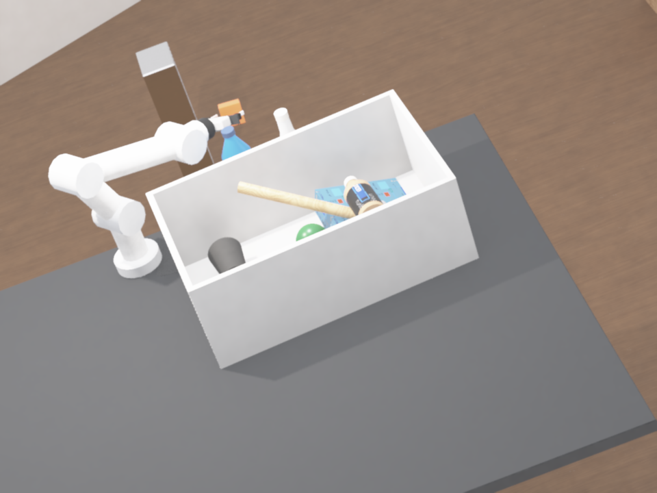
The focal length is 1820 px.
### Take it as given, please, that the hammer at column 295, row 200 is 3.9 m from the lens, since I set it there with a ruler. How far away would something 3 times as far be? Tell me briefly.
That would be 11.7 m.

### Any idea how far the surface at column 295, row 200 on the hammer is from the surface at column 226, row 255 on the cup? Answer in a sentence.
The 3D distance between the surface at column 295, row 200 on the hammer and the surface at column 226, row 255 on the cup comes to 0.21 m.

